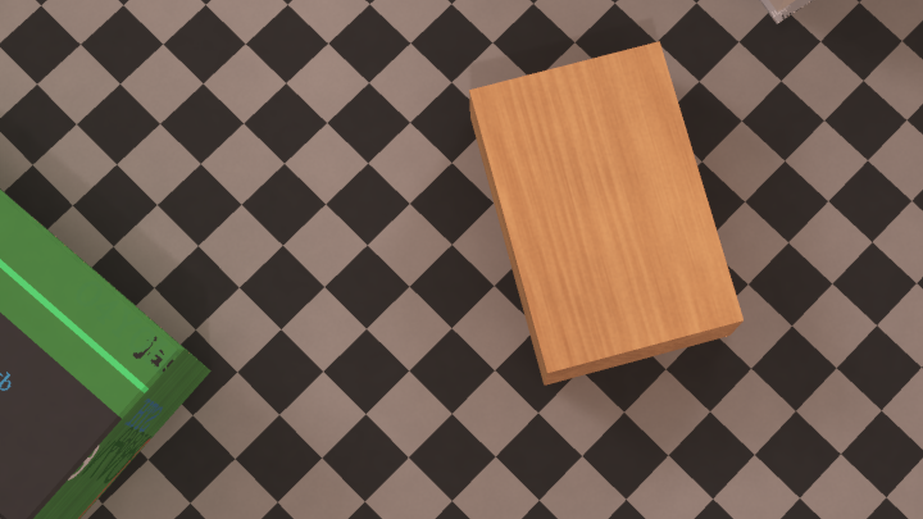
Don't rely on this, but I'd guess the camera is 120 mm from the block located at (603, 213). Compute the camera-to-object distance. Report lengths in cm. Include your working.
Physical size ≈ 6.3 cm
Edges: (565, 66), (645, 358)
Apparent size = √((645 − 565)² + (358 − 66)²) = 303 px
Focal length ≈ 1780 px
Depth = focal length × physical size ÷ apparent size = 1780 × 6.3 ÷ 303 = 37.0 cm
